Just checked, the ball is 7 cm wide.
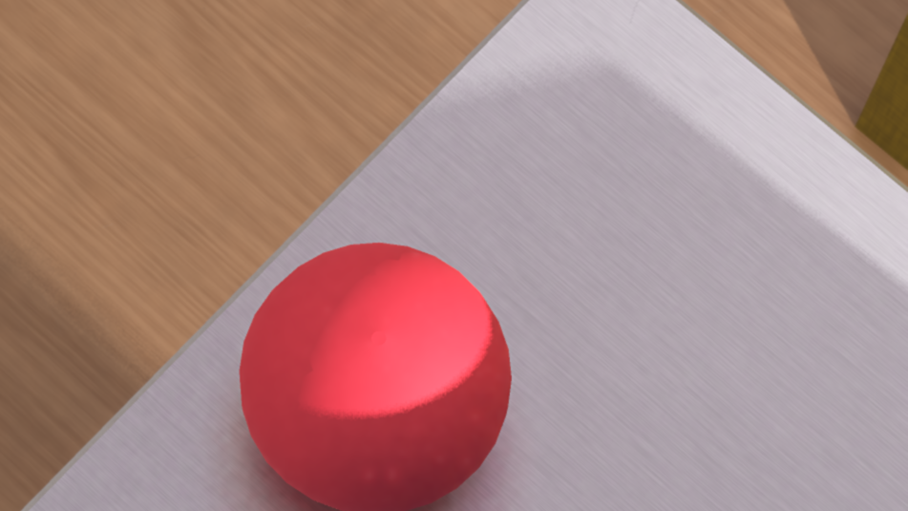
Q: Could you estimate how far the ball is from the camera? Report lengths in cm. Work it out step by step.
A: Real size = 7.0 cm (from the question)
Endpoints: (279, 474), (470, 284)
Size in the image = √((470 - 279)² + (474 - 284)²) = 269 px
Focal length ≈ 3240 px
Depth = focal length · real size / size in the image = 3240 · 7.0 / 269 = 84.3 cm
